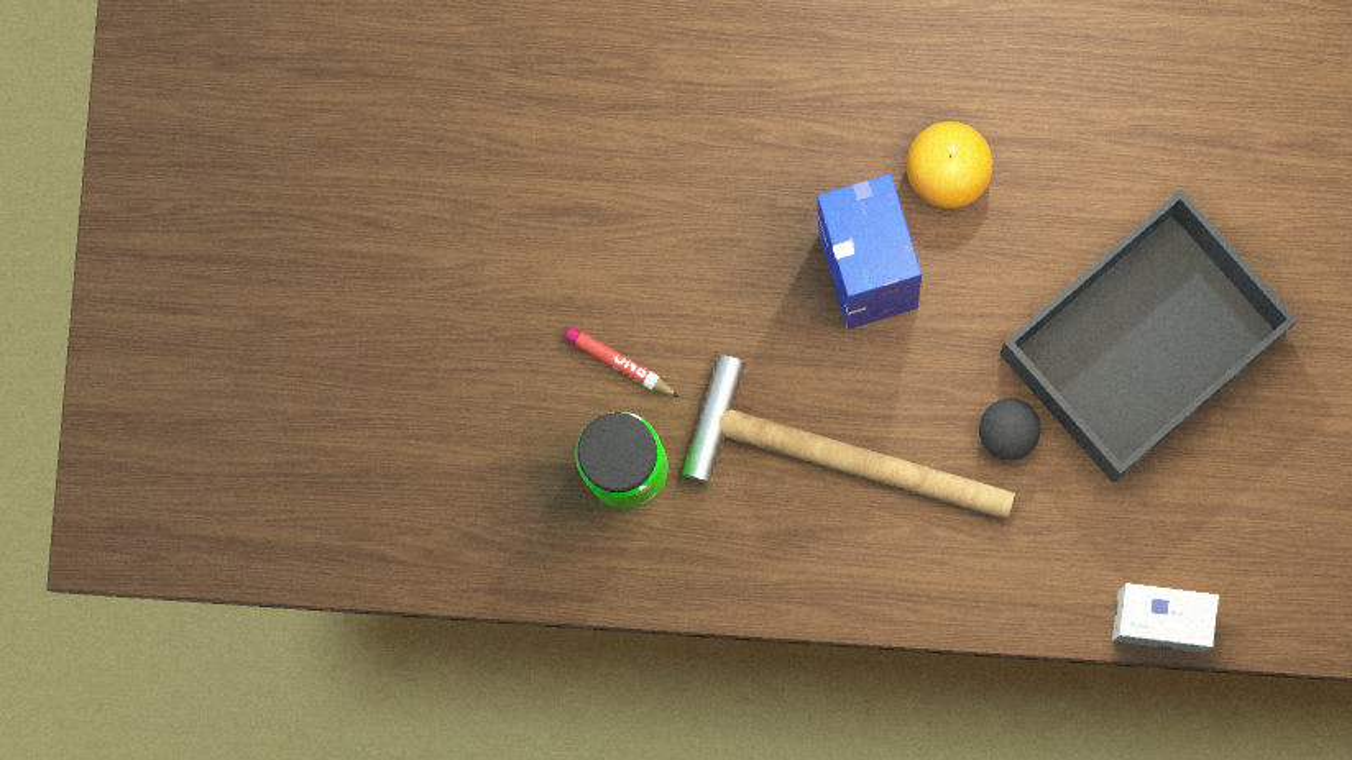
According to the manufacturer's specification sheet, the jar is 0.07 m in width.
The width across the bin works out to 0.21 m.
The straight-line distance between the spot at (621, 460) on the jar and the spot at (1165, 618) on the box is 0.48 m.
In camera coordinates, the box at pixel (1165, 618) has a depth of 2.58 m.
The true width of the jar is 0.07 m.
